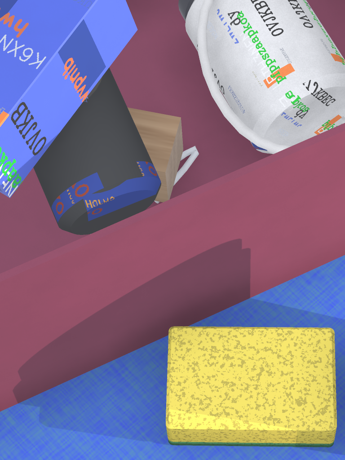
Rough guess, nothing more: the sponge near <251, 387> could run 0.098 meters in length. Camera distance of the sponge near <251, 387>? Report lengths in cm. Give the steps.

Physical size ≈ 10.3 cm
Edges: (166, 386), (335, 387)
Size in pixels = √((335 - 166)² + (387 - 386)²) = 169 px
Focal length ≈ 1380 px
Depth = focal length · physical size / size in pixels = 1380 · 10.3 / 169 = 84.1 cm
